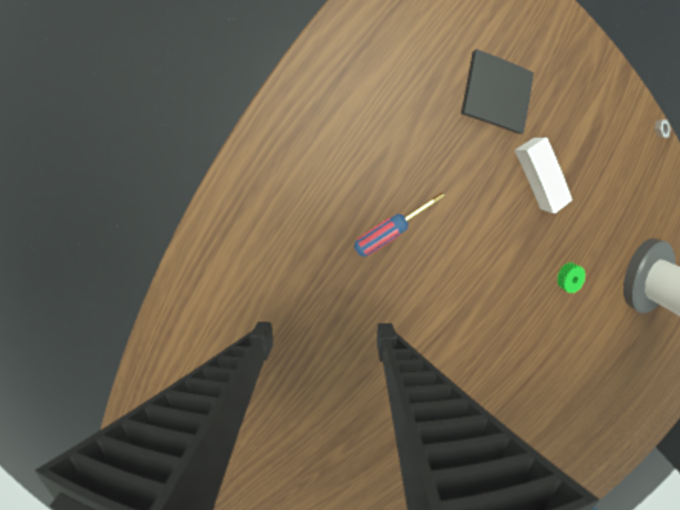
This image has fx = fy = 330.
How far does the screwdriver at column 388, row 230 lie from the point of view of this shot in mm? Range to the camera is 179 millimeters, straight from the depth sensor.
179 millimeters.
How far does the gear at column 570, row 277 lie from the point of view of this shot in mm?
Approximately 190 millimeters.
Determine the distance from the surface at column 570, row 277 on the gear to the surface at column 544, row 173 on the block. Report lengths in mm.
Approximately 79 millimeters.
